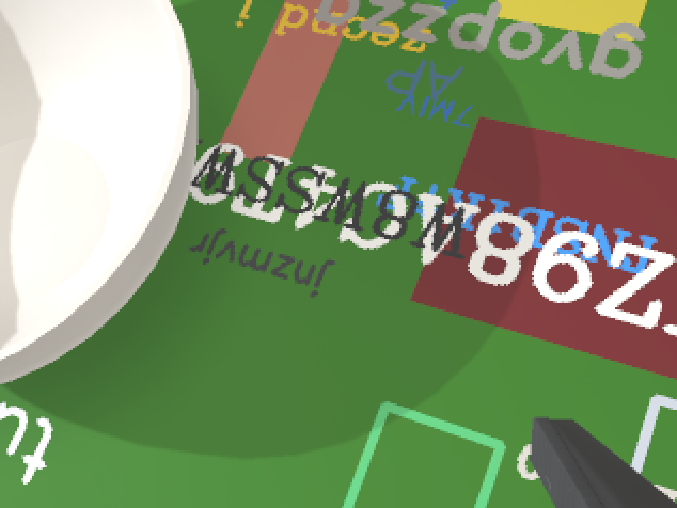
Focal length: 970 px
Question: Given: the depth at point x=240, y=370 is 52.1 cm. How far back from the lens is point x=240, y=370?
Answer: It's 52.1 cm away.

